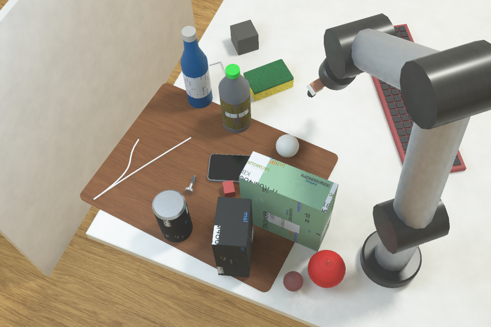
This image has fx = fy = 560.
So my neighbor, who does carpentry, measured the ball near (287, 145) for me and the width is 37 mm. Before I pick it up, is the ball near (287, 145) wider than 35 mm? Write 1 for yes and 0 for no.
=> 1
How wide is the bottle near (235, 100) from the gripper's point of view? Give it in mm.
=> 47 mm
